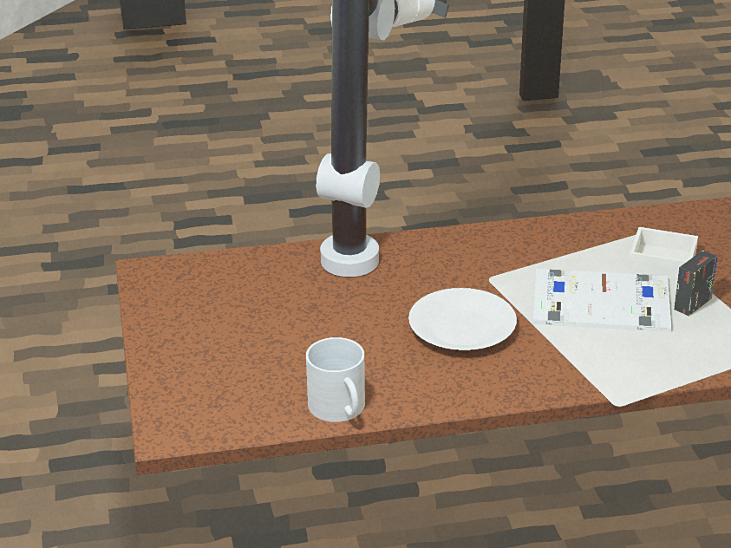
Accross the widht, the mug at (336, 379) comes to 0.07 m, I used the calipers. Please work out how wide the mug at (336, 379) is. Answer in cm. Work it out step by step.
True size = 7.0 cm (as stated)
Answer: 7.0 cm
